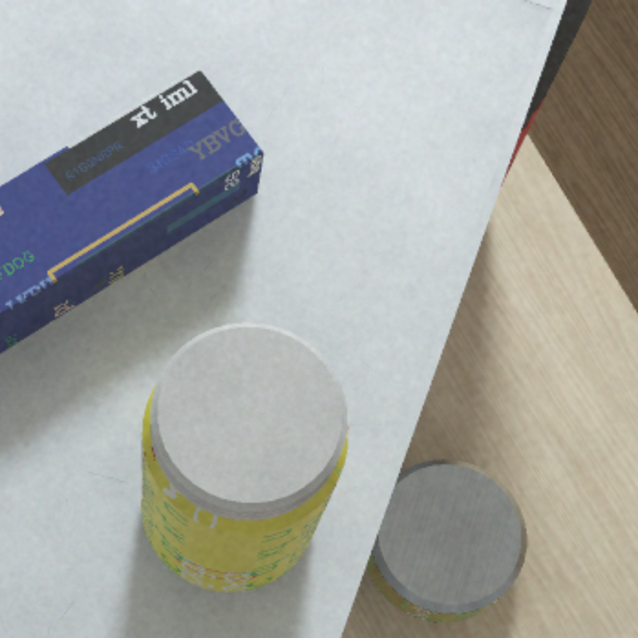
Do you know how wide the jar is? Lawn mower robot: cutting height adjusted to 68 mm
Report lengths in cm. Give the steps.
Depth ≈ 47.8 cm
Edges: (141, 457), (344, 457)
Span in pixels = 344 − 141 = 203 px
Focal length ≈ 1620 px
True span = depth × span in pixels ÷ focal length = 47.8 × 203 ÷ 1620 = 6.0 cm
